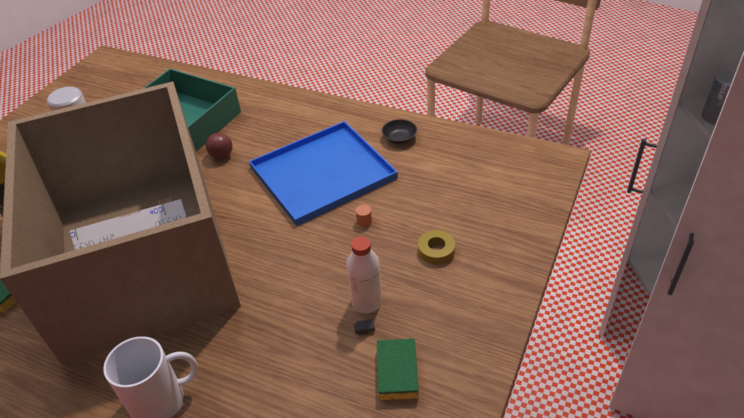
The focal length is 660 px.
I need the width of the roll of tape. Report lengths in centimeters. 6.6 cm, roughly.
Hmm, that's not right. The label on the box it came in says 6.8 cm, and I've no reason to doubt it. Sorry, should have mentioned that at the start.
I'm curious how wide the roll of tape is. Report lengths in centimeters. The answer is 6.8 cm.
